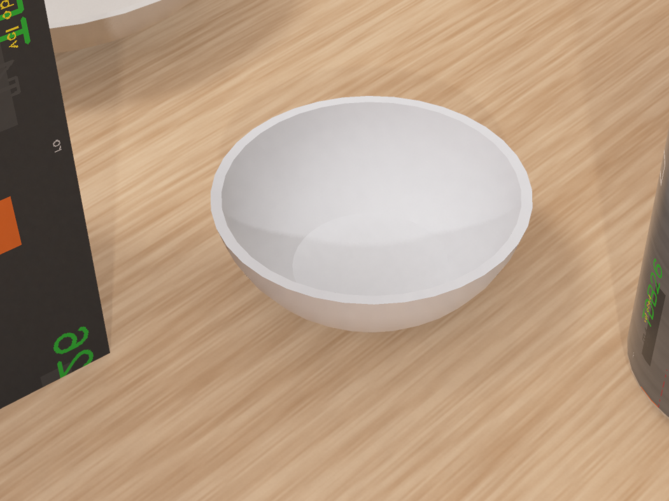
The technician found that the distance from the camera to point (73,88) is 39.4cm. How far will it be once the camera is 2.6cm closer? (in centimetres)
36.8
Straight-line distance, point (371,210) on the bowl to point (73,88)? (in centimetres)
10.7
